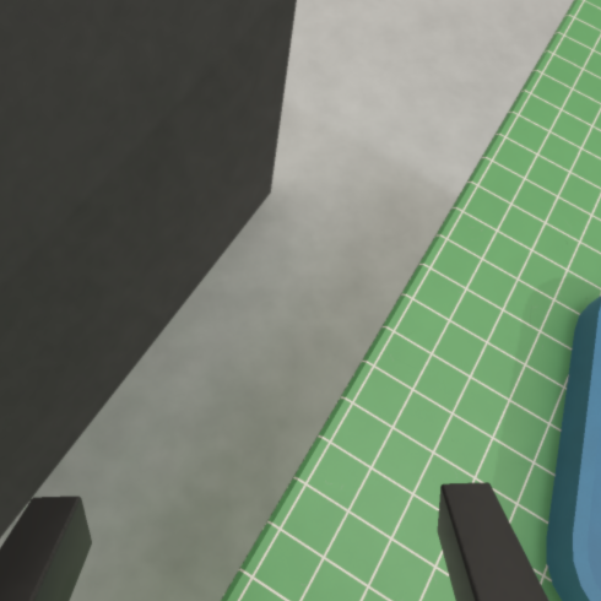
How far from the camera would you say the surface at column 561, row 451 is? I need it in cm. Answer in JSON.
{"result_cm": 28.5}
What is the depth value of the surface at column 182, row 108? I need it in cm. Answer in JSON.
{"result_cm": 65.2}
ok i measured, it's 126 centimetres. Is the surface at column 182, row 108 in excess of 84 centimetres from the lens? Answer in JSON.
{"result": true}
